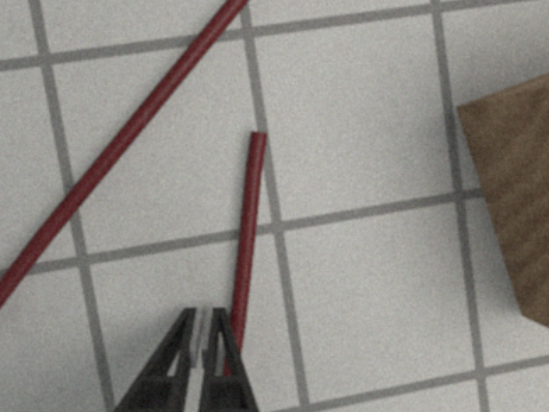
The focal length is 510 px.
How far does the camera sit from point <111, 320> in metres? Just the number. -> 0.11
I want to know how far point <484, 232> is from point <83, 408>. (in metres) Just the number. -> 0.1
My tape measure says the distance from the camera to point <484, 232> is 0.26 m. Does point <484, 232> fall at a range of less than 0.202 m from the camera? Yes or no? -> No.
